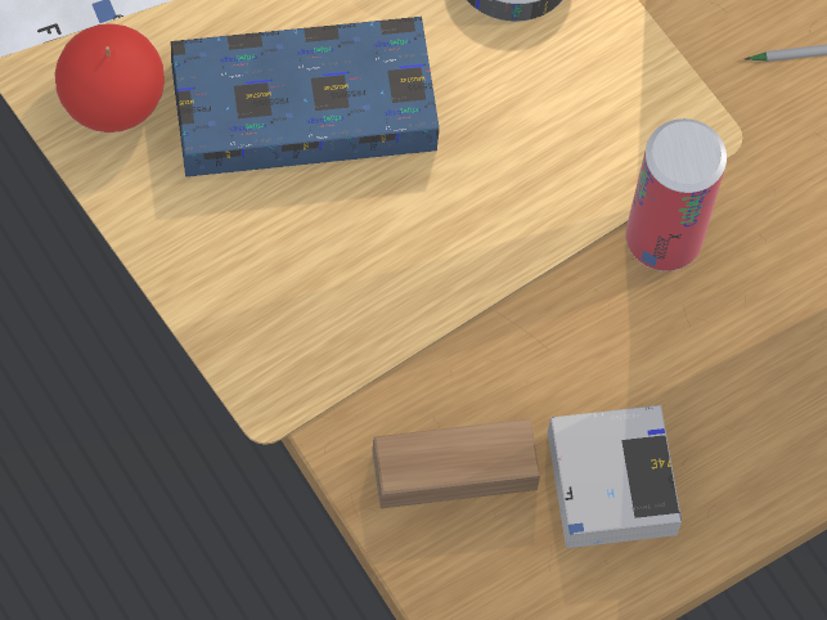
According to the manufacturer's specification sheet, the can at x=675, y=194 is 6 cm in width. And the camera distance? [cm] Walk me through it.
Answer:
Physical size ≈ 6.0 cm (from the question)
Edges: (636, 183), (713, 205)
Apparent size = √((713 - 636)² + (205 - 183)²) = 80 px
Focal length ≈ 3480 px
Depth = focal length · physical size / apparent size = 3480 · 6.0 / 80 = 261.0 cm
